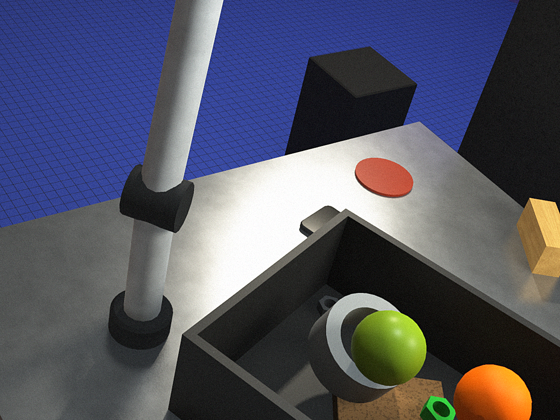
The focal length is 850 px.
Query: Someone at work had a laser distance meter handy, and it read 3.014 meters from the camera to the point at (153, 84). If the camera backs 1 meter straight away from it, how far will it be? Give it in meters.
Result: 4.014 meters
